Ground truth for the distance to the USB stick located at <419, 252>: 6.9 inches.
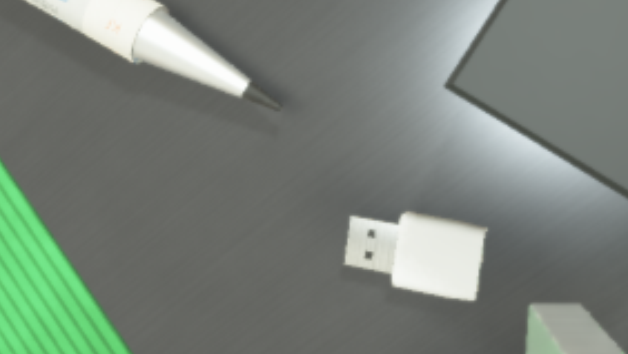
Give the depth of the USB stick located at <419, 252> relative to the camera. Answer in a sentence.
Relative to the camera, the USB stick located at <419, 252> sits at a depth of 6.9 inches.
